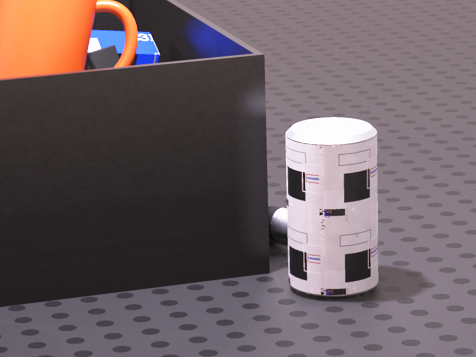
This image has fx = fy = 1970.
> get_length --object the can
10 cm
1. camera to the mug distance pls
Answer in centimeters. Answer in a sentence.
That's 110 cm.
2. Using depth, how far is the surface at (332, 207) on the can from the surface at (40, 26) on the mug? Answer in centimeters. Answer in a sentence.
I get 19 cm.
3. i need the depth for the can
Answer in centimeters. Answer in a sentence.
That's 106 cm.
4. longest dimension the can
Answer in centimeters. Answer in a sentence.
The stated value is 10 cm.
